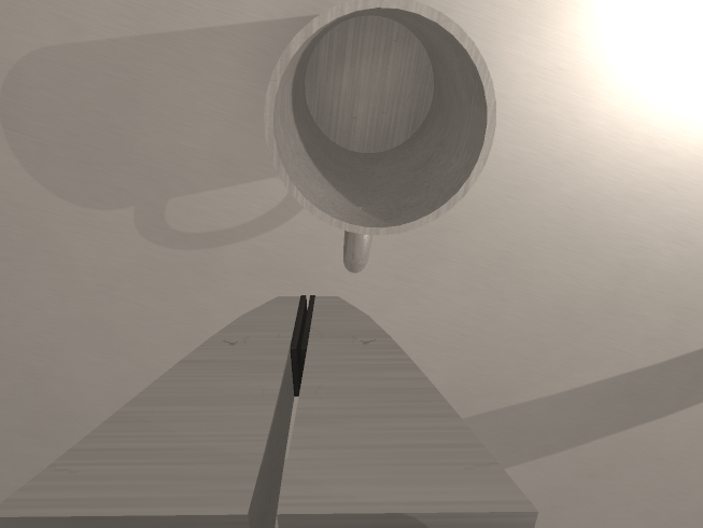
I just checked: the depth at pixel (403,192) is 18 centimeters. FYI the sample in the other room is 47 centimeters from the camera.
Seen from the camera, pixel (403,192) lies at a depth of 18 centimeters.
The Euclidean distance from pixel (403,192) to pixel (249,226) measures 12 centimeters.
